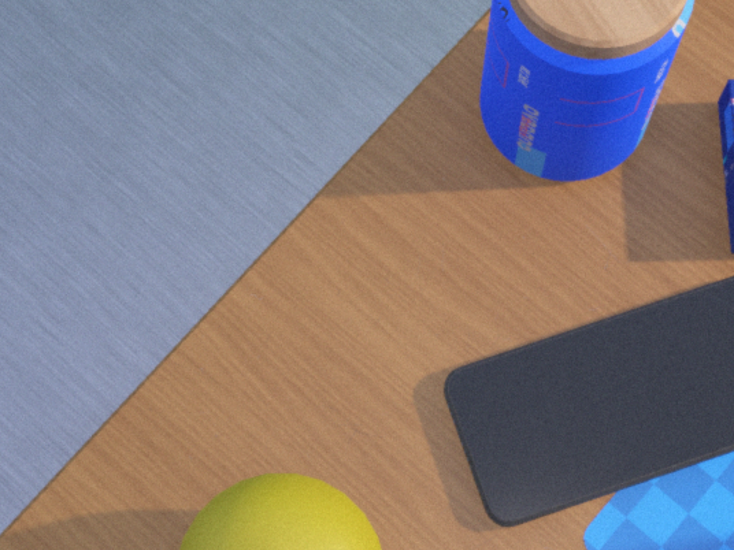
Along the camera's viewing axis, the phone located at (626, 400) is 72.1 cm out.
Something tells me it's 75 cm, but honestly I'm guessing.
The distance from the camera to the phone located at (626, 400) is 72.1 cm.
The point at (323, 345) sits 73.9 cm from the camera.
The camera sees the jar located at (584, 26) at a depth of 61.8 cm.
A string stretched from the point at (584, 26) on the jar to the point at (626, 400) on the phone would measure 17.9 cm.
